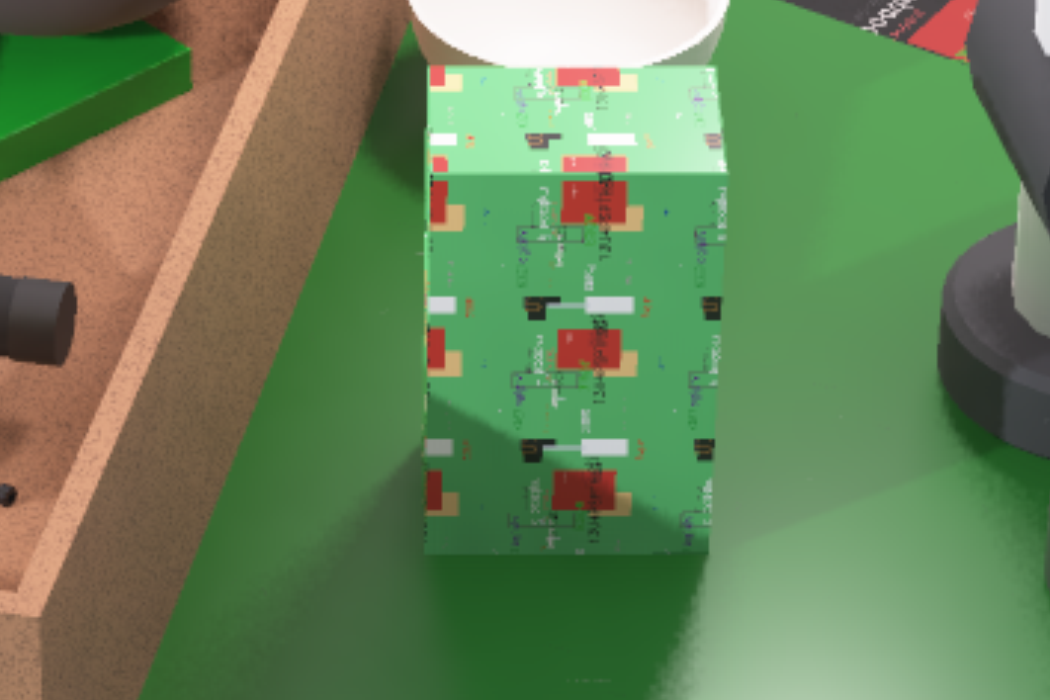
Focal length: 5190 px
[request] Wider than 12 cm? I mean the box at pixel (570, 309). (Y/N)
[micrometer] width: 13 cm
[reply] Y
